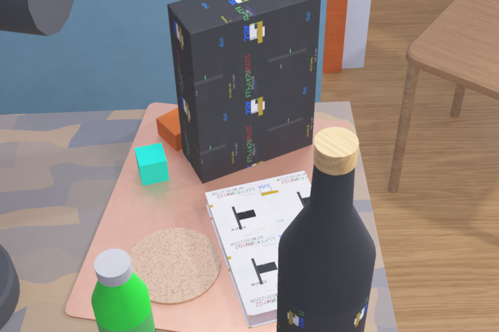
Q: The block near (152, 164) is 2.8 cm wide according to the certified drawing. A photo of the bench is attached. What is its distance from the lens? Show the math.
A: Physical size = 2.8 cm, as given
Edges: (137, 167), (166, 161)
Apparent size = √((166 - 137)² + (167 - 161)²) = 30 px
Focal length ≈ 770 px
Depth = focal length · physical size / apparent size = 770 · 2.8 / 30 = 71.9 cm
